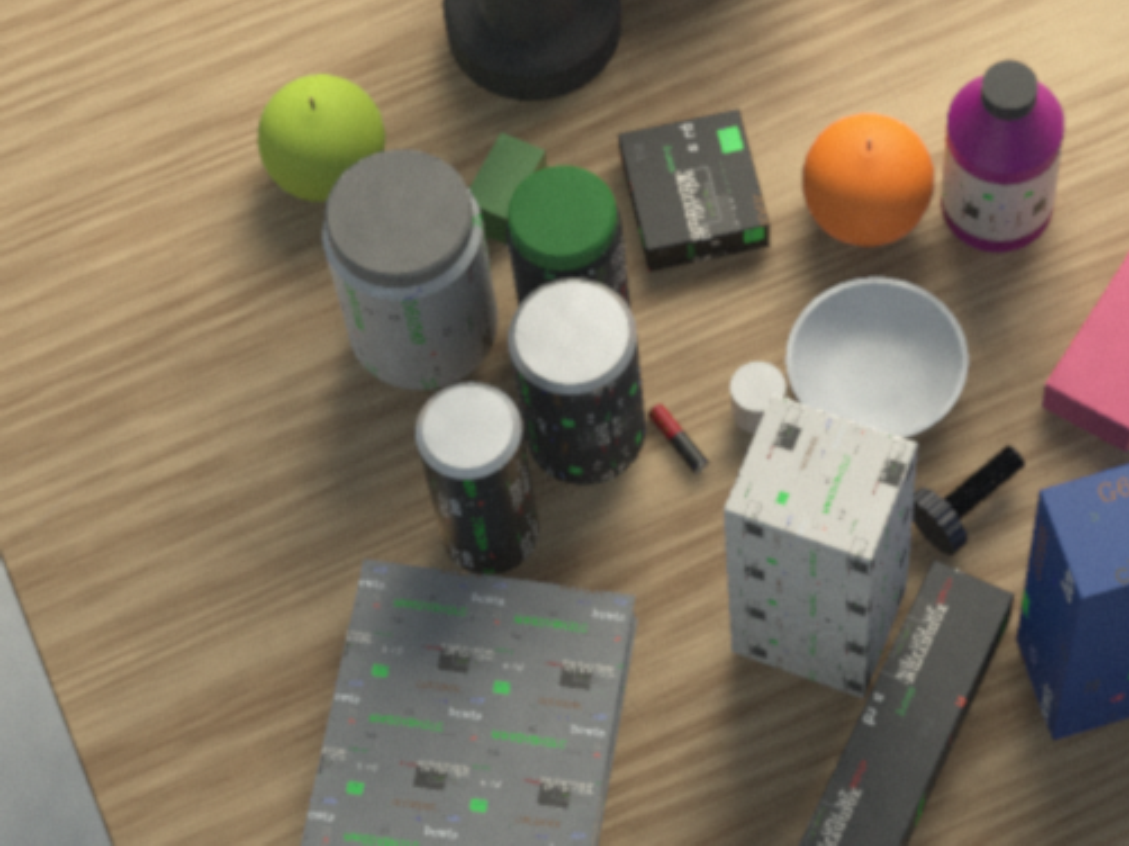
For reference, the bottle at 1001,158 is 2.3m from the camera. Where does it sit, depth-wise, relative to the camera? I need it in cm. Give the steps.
Depth ~ 230.0 cm (your figure)
So the depth is 230.0 cm.
